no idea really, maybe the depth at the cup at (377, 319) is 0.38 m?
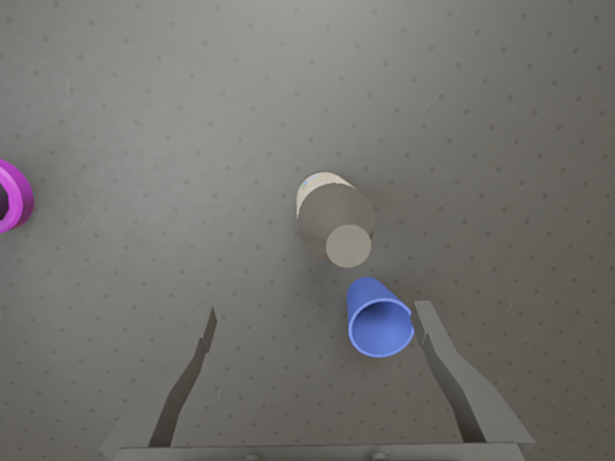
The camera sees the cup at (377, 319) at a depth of 0.419 m.
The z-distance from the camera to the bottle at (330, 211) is 0.236 m.
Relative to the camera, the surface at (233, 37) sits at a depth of 0.347 m.
